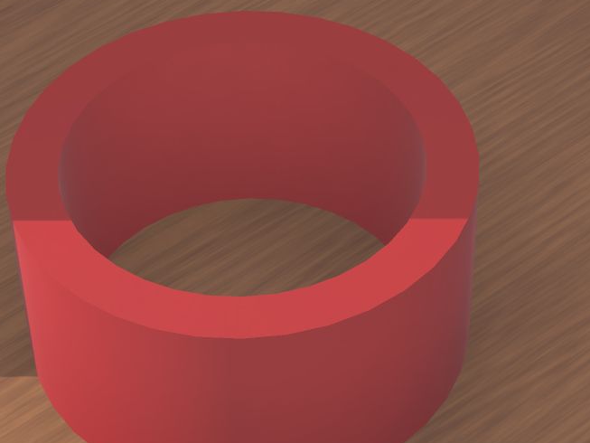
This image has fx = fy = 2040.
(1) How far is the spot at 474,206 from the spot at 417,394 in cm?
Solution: 4.1
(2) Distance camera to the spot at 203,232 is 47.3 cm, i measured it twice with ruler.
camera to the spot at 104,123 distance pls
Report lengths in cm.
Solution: 44.2
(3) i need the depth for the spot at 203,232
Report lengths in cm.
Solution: 47.3
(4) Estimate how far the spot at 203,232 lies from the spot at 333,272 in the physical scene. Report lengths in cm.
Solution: 3.3
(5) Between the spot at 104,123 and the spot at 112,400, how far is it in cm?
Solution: 6.6
